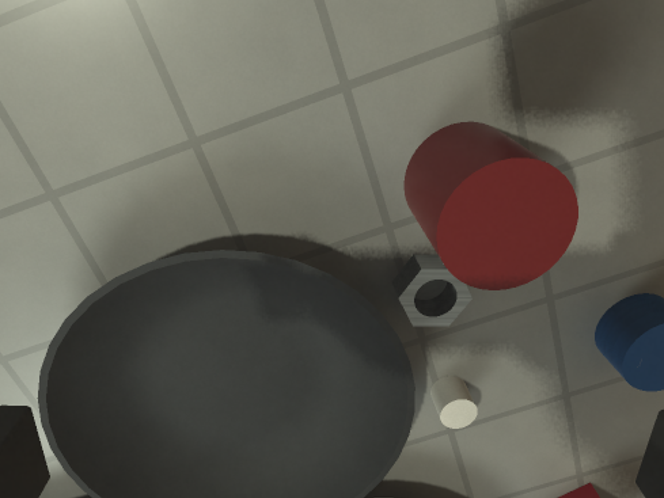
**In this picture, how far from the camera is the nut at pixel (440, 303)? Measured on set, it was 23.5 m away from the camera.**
23.5 m can't be right. It looks like about 23.5 centimetres.

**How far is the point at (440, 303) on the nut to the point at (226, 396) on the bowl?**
about 10.1 centimetres

